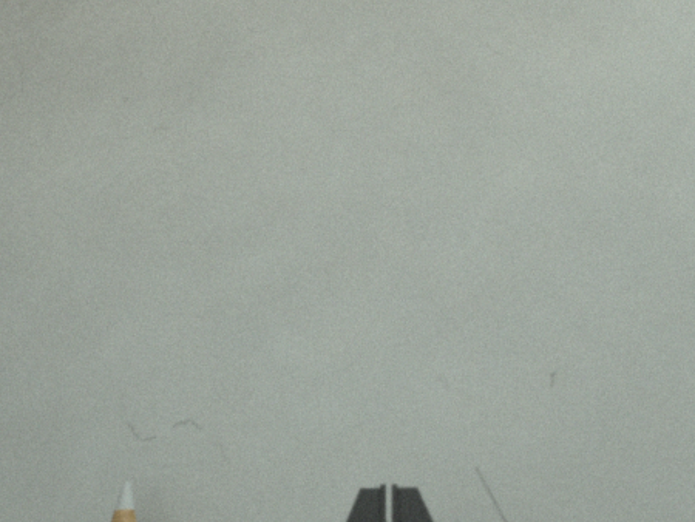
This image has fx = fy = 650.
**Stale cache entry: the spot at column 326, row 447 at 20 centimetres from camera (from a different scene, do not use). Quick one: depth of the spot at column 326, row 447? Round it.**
Somewhere near 16 centimetres.

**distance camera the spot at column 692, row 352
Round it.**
Roughly 14 centimetres.

